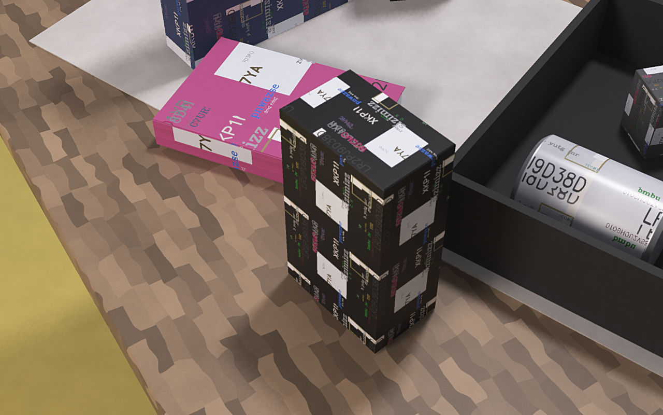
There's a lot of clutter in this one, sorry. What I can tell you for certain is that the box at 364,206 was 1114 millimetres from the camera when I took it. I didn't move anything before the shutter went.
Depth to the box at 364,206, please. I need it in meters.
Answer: The box at 364,206 is at a depth of 1.114 m.
